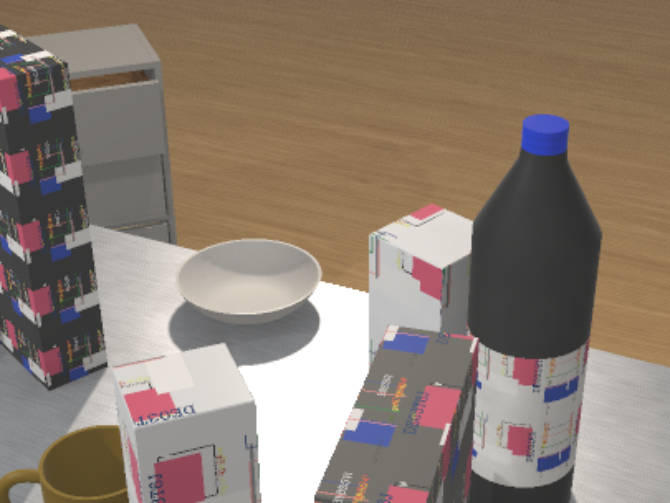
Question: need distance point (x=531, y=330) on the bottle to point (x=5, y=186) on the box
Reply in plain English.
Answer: Point (x=531, y=330) on the bottle and point (x=5, y=186) on the box are 0.441 m apart.

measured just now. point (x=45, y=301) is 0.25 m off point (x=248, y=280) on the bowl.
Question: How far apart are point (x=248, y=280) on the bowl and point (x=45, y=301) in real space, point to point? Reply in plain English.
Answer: The distance from point (x=248, y=280) on the bowl to point (x=45, y=301) is 0.25 m.

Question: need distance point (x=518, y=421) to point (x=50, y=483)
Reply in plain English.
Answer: The vector from point (x=518, y=421) to point (x=50, y=483) has a length of 0.345 m.

